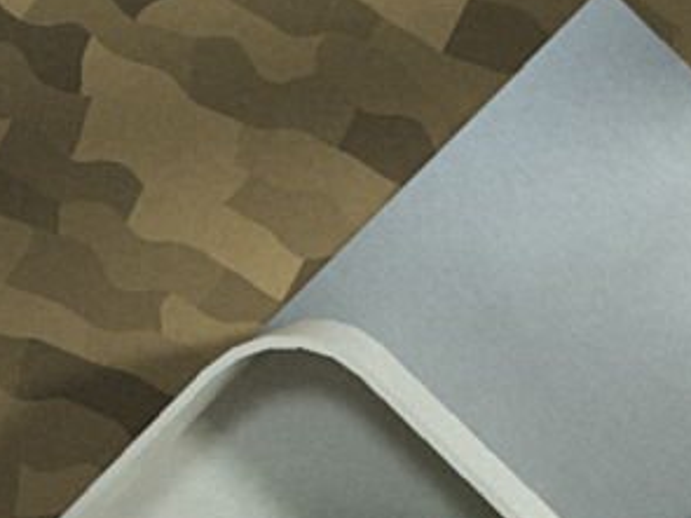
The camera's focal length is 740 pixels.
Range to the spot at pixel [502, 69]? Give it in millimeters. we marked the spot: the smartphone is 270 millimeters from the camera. 276
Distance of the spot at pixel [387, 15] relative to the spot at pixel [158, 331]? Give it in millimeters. 149
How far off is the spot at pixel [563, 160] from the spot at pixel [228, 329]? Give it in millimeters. 142
